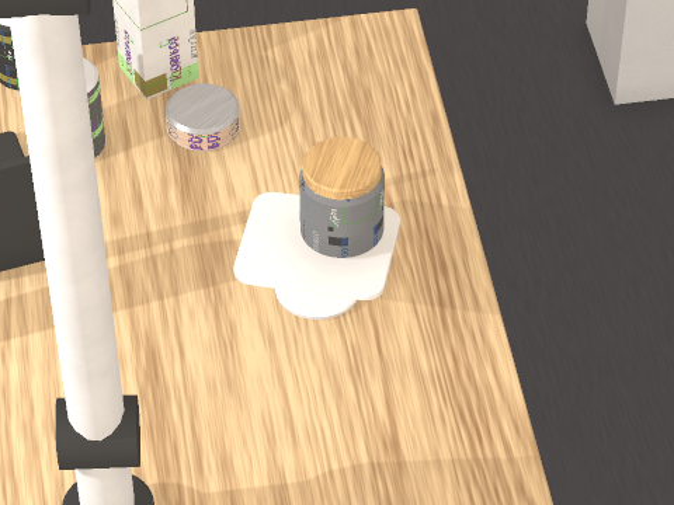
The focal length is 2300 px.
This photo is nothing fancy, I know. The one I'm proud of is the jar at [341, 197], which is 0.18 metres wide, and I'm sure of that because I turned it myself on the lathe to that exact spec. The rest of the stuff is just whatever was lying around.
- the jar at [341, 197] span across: 0.18 metres
